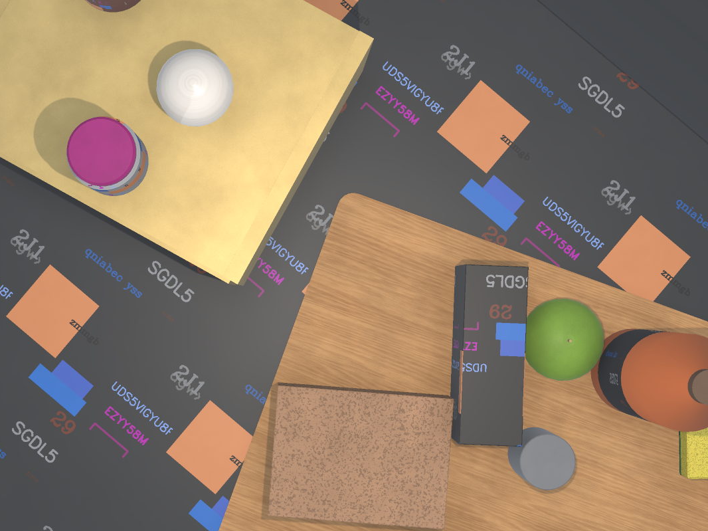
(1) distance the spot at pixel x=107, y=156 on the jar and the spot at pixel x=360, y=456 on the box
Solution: 44 cm
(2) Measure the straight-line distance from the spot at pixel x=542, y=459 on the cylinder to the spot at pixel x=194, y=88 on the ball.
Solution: 51 cm
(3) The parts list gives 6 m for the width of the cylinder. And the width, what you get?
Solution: That 6 m doesn't fit this picture. I'd estimate 6 cm.
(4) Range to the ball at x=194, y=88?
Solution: 145 cm
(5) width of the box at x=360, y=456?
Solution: 18 cm
